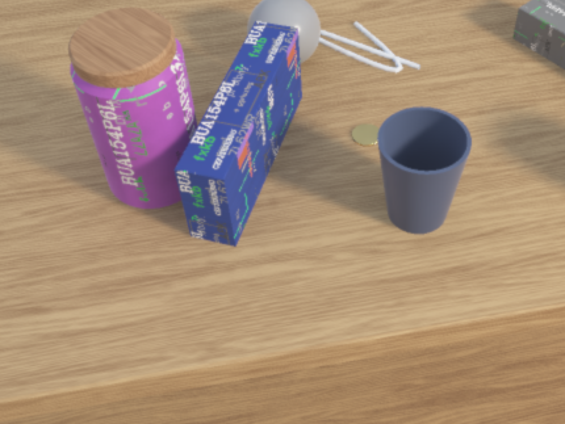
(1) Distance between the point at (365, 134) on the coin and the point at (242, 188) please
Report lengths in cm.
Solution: I'd say 13.9 cm.
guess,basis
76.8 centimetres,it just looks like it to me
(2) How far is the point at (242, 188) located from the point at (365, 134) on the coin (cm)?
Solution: They're about 13.9 cm apart.
